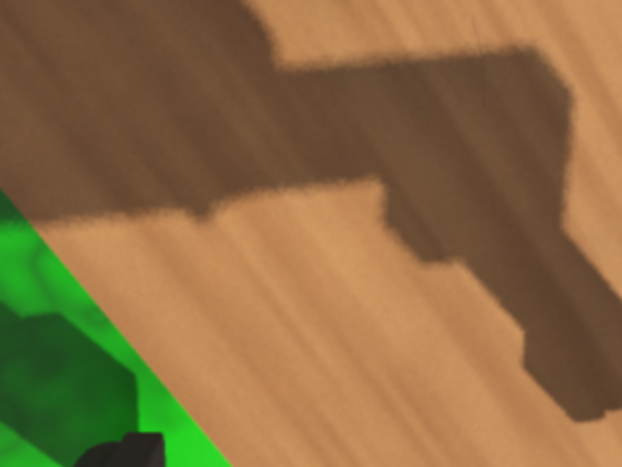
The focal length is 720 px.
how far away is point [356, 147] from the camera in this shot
0.11 m
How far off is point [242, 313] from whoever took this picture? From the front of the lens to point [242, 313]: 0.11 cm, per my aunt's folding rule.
It looks closer to 0.11 m, so I'd double-check that 0.11 cm.
